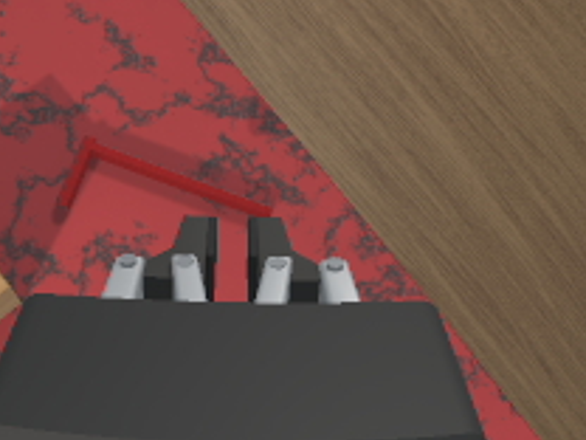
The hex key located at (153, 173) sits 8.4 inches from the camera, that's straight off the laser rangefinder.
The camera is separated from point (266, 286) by 5.3 inches.
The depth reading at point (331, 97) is 49.3 inches.
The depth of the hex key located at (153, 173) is 8.4 inches.
